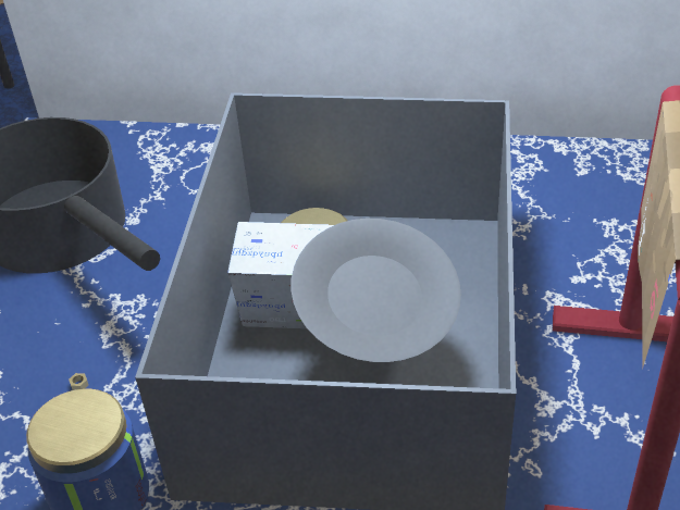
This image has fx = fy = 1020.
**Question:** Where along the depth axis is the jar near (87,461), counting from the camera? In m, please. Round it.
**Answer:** 0.84 meters

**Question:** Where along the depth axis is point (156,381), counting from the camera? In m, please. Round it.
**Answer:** 0.82 meters

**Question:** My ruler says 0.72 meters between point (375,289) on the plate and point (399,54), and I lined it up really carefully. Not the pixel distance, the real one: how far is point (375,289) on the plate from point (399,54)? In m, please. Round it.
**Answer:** 0.72 meters

